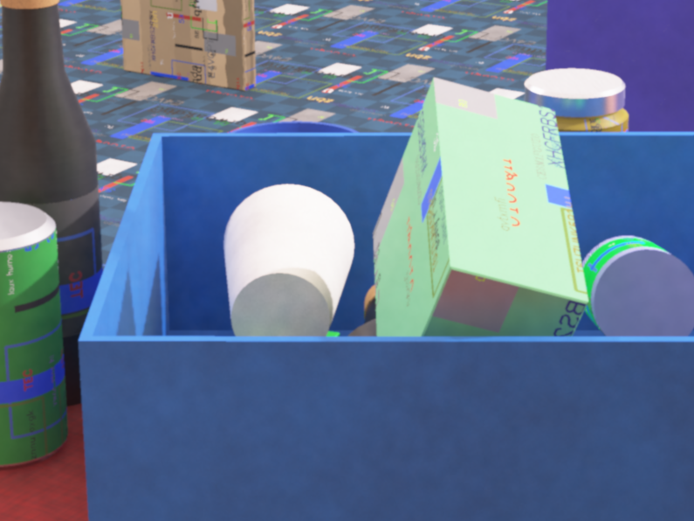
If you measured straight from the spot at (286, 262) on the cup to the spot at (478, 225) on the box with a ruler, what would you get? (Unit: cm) 17.2 centimetres
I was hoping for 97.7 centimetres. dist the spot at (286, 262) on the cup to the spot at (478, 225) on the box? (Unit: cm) 17.2 centimetres
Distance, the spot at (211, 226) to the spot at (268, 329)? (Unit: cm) 13.4 centimetres
